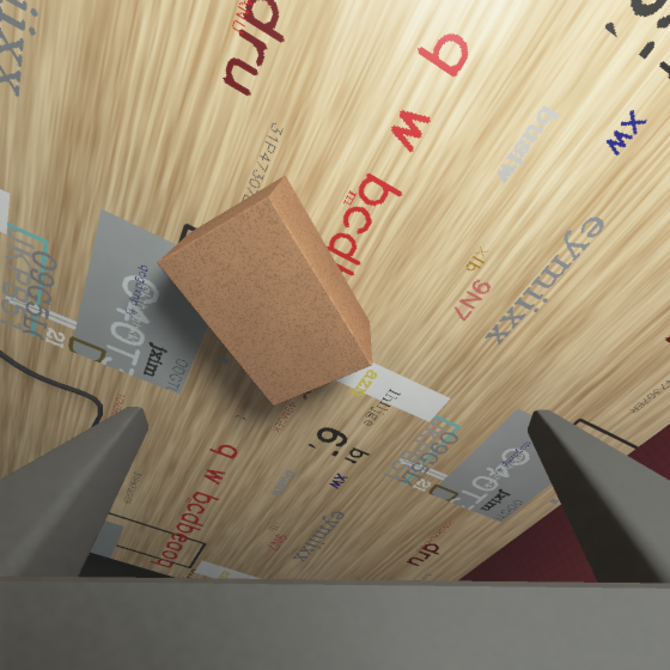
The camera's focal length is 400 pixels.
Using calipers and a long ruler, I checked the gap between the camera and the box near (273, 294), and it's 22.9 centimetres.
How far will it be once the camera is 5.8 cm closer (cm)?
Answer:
17.1 cm
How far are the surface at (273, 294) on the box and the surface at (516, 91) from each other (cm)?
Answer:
17.5 cm
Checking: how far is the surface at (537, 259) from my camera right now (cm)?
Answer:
27.1 cm
